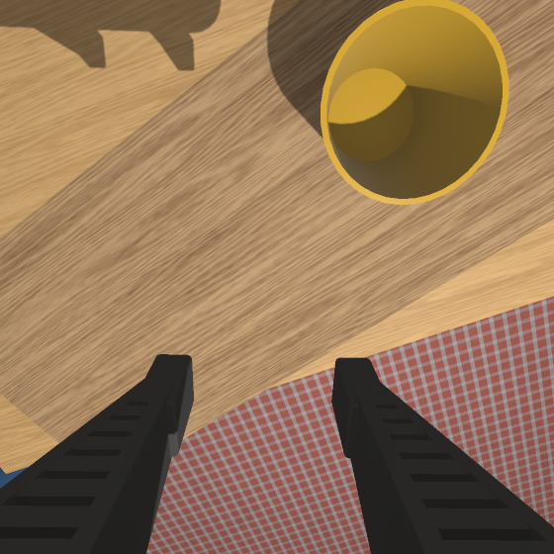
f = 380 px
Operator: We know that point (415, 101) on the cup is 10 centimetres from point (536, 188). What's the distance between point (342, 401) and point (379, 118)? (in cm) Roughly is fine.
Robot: 19 centimetres.
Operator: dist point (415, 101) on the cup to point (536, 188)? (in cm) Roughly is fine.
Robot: 10 centimetres.
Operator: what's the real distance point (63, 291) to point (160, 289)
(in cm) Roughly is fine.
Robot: 6 centimetres.
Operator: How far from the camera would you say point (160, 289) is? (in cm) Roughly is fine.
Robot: 26 centimetres.
